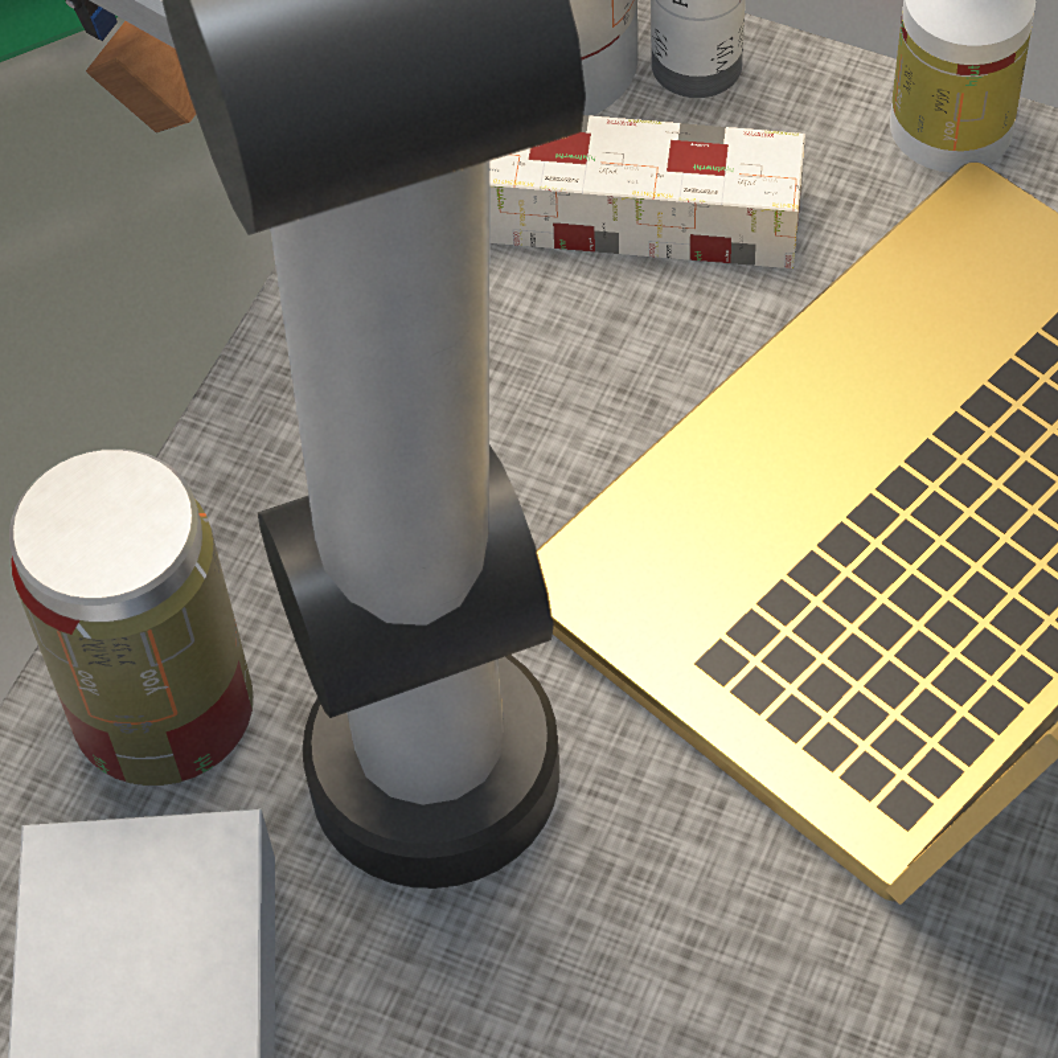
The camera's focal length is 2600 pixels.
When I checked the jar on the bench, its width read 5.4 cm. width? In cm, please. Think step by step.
True size = 5.4 cm (given)
Answer: 5.4 cm
